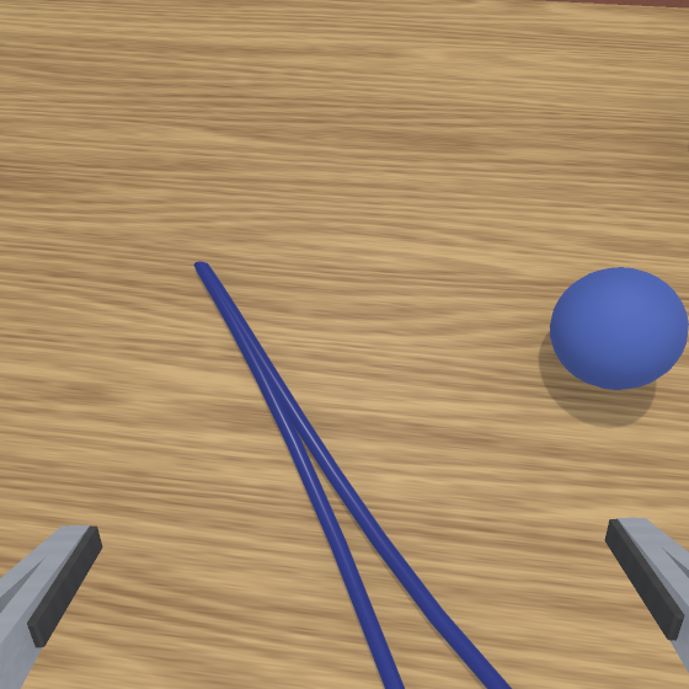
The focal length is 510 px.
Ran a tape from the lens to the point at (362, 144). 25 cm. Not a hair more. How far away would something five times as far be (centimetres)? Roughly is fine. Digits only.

125

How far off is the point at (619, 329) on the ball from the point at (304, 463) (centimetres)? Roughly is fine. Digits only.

11

